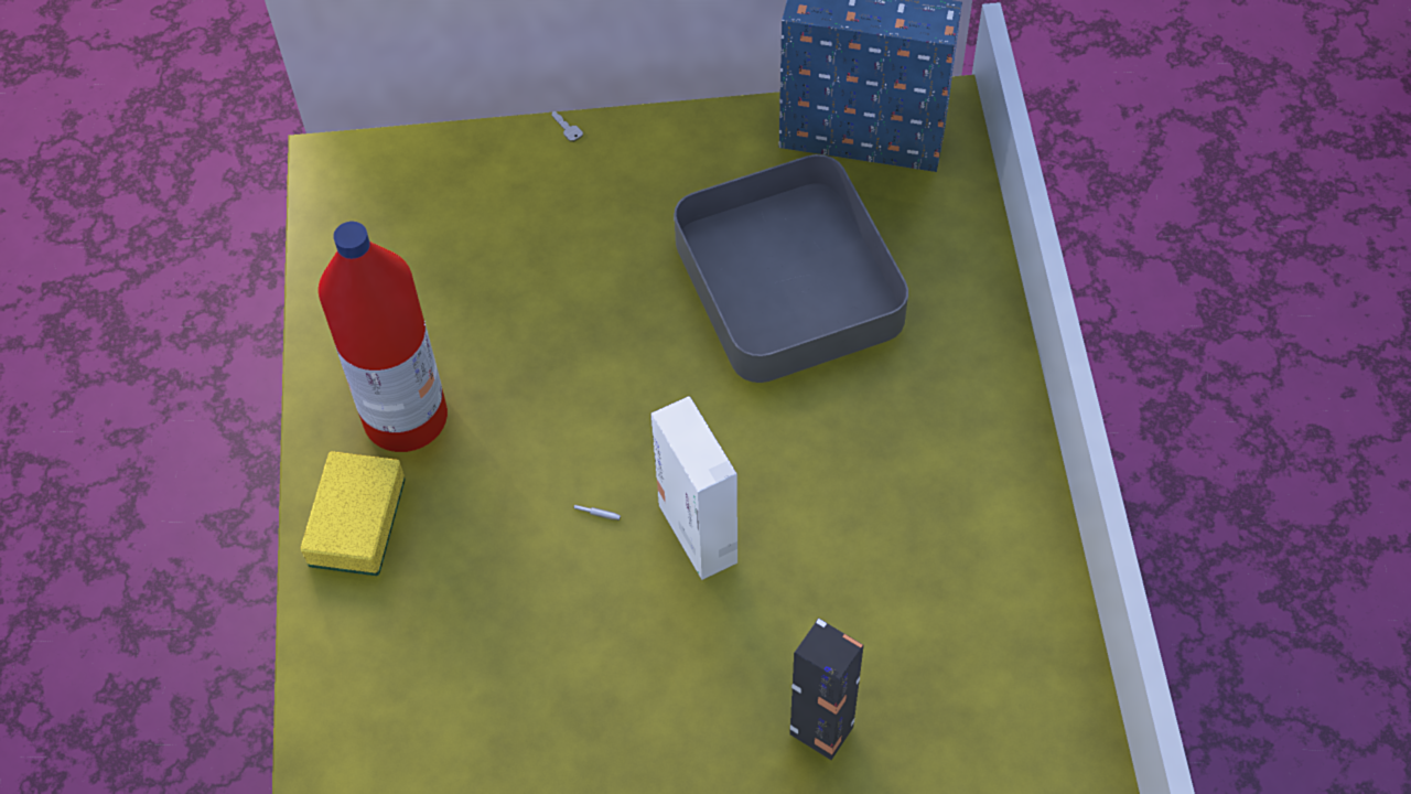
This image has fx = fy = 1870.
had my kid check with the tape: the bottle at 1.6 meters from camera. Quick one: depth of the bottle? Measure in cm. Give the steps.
Distance ≈ 160.0 cm, as given
No estimate is needed, so the answer is 160.0 cm.
